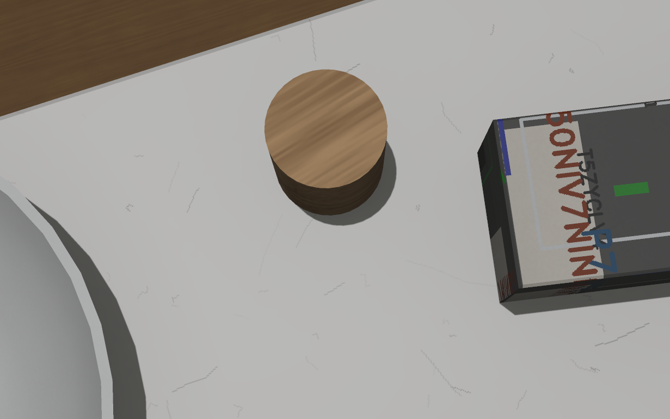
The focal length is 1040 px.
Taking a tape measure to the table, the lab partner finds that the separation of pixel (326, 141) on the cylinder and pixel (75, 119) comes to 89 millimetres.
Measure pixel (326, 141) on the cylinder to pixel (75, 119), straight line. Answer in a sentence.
As the crow flies, pixel (326, 141) on the cylinder to pixel (75, 119) is 89 millimetres.
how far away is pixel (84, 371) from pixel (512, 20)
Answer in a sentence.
The direct distance between pixel (512, 20) and pixel (84, 371) works out to 166 millimetres.
